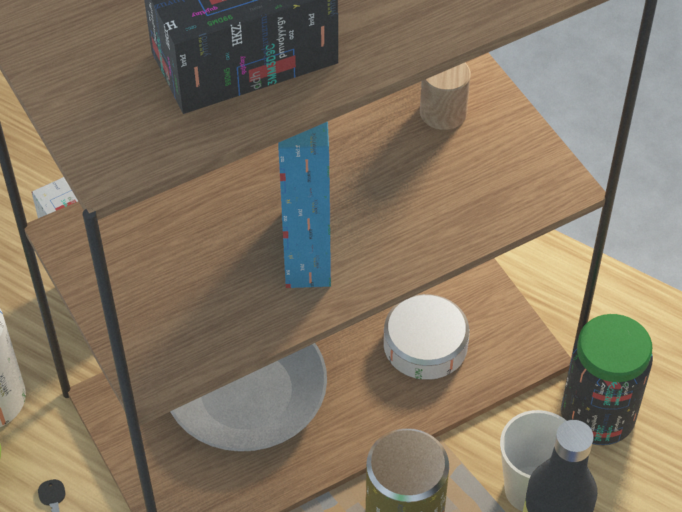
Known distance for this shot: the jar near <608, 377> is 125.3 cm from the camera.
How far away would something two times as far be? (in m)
2.506

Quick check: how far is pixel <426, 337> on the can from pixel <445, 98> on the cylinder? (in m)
0.241

